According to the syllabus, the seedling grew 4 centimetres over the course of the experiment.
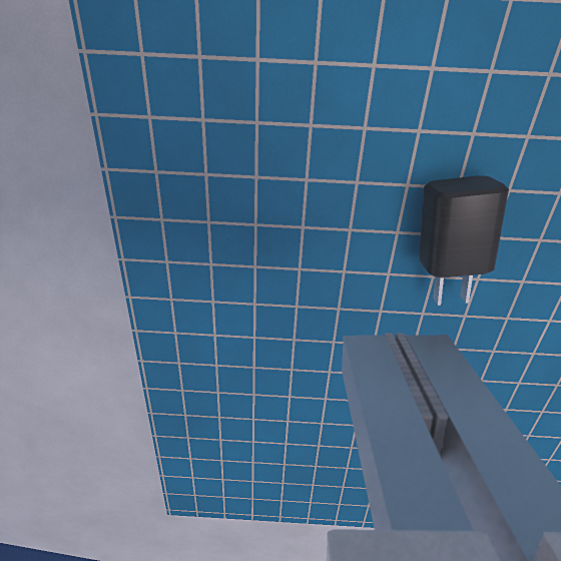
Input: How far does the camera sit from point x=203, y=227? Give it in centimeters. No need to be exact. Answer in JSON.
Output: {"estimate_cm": 17}
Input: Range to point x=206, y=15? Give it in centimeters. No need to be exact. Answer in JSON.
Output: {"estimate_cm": 13}
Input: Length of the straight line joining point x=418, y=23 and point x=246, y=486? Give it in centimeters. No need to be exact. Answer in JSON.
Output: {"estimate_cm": 29}
